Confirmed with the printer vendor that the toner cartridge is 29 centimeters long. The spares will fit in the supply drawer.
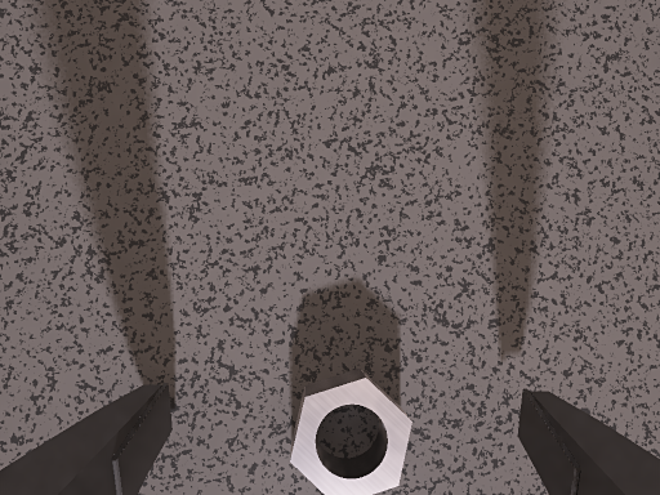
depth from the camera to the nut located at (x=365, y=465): 12 centimeters.
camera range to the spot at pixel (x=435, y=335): 13 centimeters.
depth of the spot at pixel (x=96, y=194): 13 centimeters.
